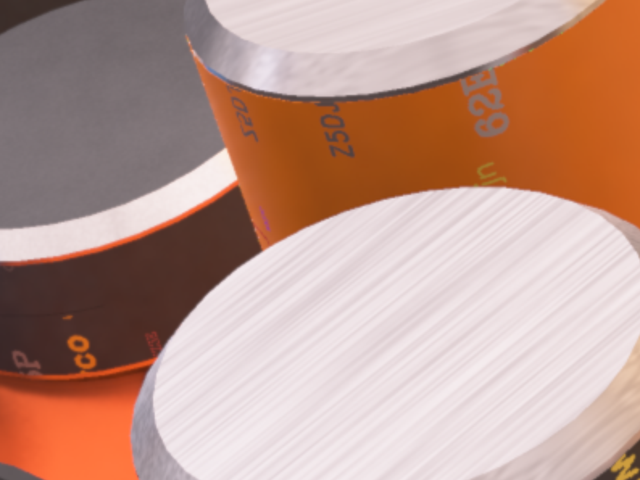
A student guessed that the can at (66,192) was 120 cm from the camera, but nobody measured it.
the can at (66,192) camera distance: 59.7 cm
